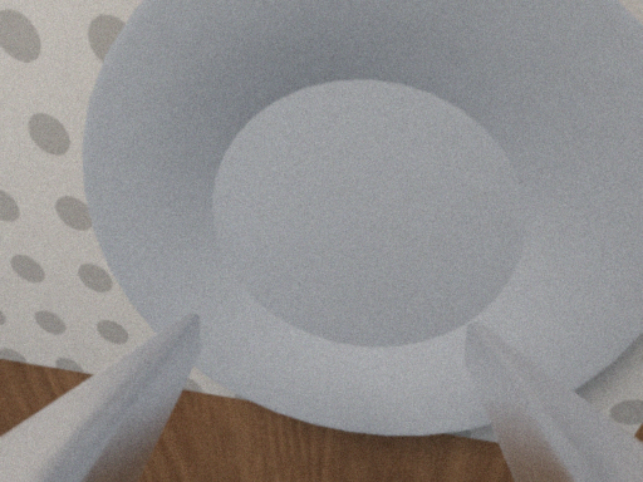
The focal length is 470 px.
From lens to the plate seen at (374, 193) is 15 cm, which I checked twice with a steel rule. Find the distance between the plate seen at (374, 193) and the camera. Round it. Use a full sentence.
The plate seen at (374, 193) has a depth from the camera of 15 cm.
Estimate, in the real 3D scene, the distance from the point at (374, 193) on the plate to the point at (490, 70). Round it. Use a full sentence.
A string stretched from the point at (374, 193) on the plate to the point at (490, 70) would measure 5 cm.
